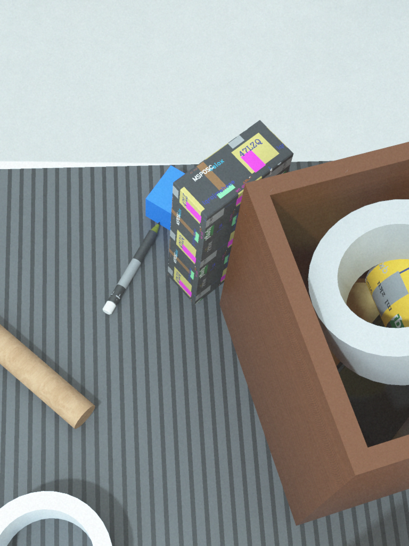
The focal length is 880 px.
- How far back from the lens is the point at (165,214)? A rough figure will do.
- About 0.79 m.
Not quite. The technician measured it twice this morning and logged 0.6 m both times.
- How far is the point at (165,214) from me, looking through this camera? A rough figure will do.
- 0.6 m.
